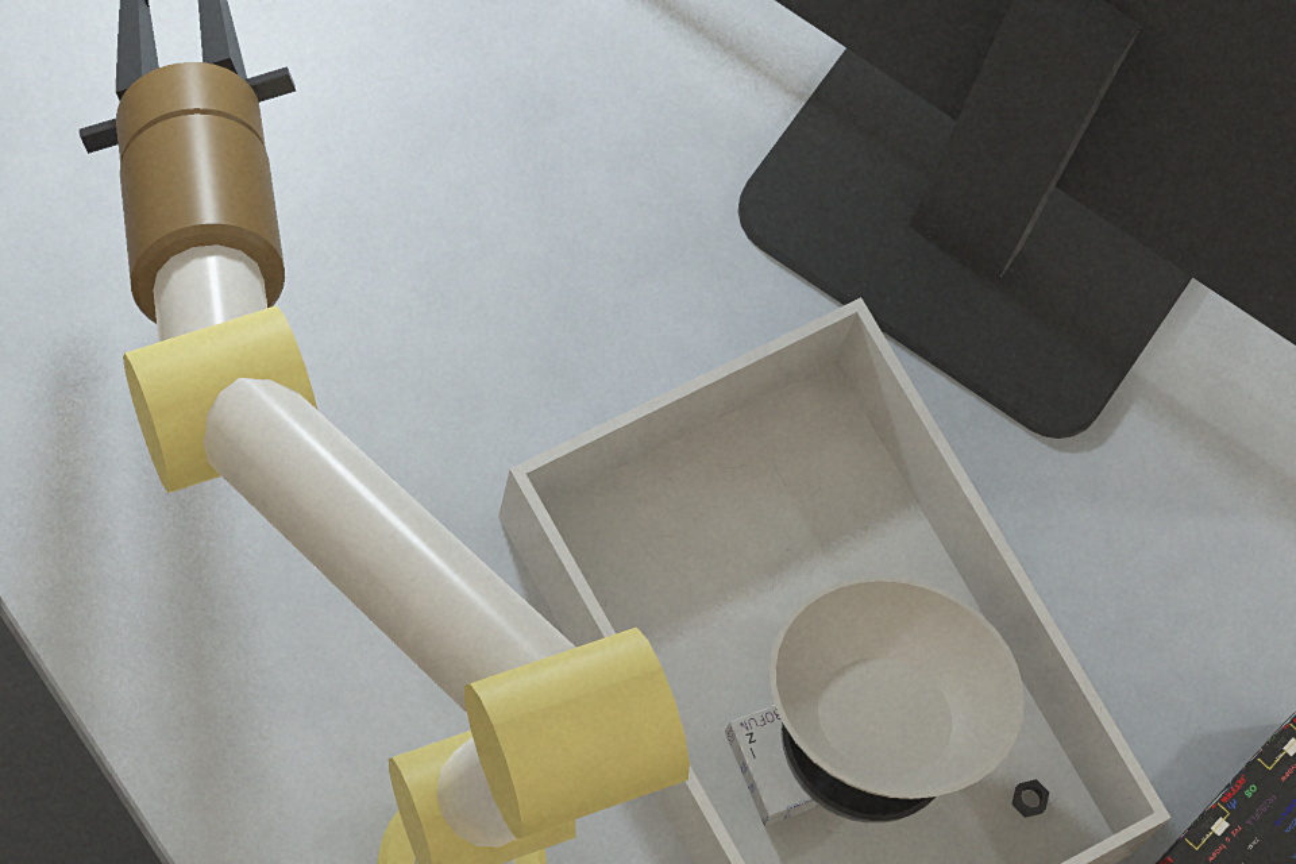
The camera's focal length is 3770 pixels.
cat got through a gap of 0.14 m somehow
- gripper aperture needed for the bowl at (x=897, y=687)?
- About 0.12 m
